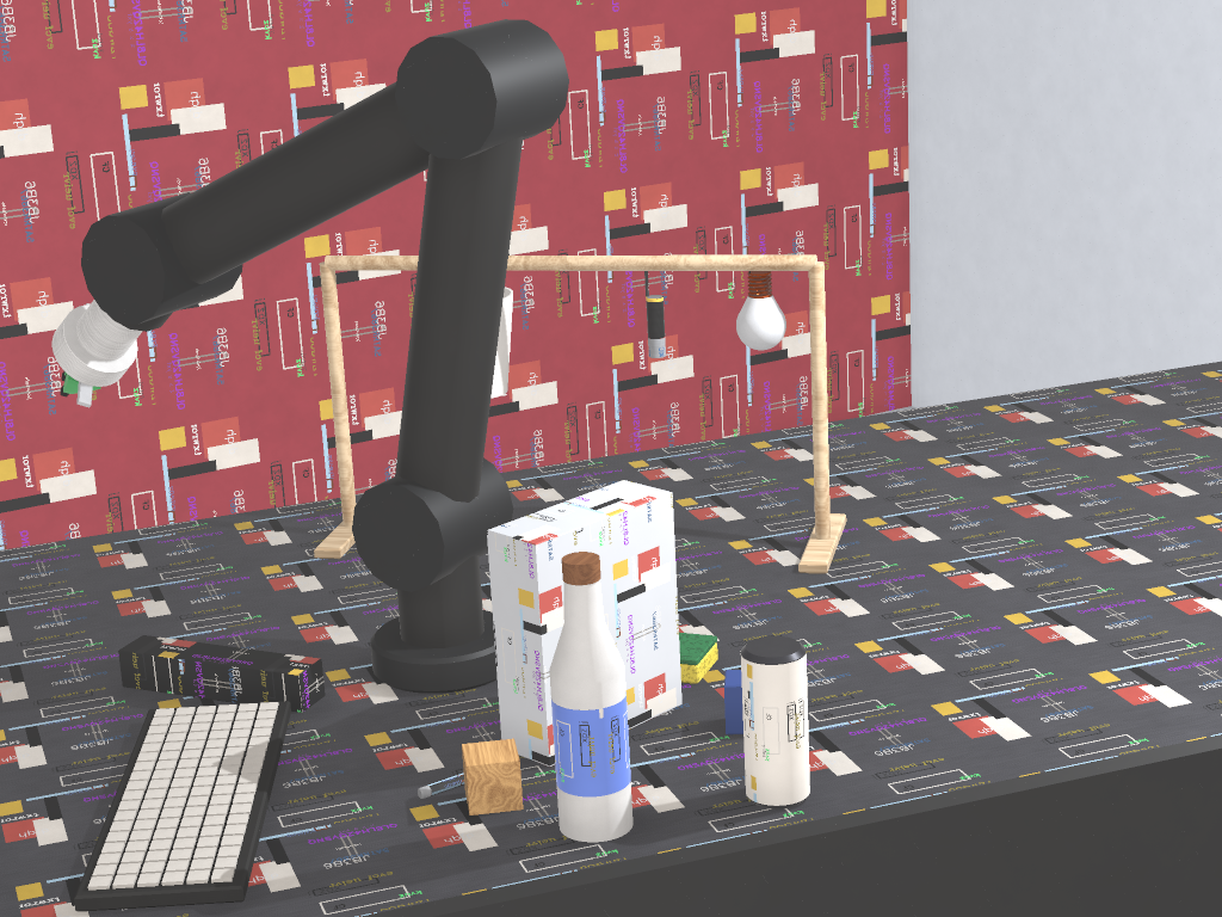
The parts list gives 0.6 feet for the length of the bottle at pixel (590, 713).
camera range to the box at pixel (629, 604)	5.1 feet.
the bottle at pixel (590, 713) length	0.6 feet.
